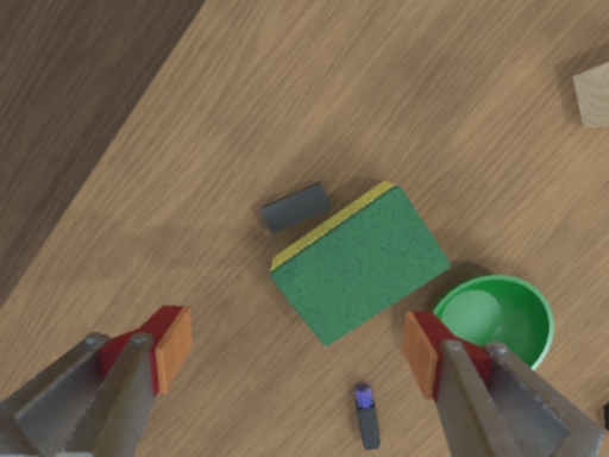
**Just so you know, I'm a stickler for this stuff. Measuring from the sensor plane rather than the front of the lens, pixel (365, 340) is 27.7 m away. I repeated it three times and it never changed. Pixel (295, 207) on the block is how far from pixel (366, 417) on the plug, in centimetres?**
roughly 17.4 cm

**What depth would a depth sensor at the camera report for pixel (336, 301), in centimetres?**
roughly 23.1 cm

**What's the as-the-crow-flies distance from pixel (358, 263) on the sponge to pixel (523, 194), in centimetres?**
roughly 13.2 cm

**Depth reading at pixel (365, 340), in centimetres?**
I think there's been a mix-up: it looks like 27.7 cm, not 27.7 m.

